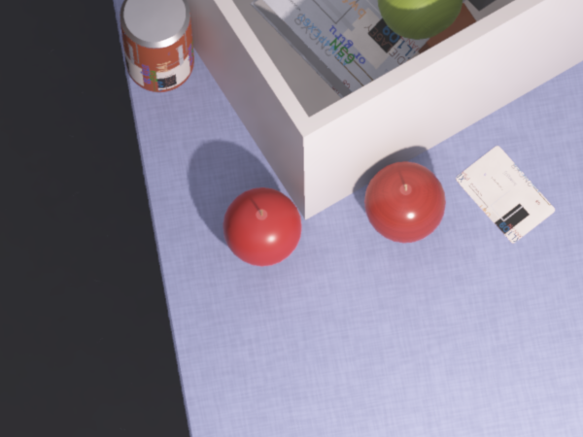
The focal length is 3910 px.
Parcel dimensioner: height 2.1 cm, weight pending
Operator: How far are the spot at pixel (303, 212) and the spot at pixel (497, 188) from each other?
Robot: 19 cm.
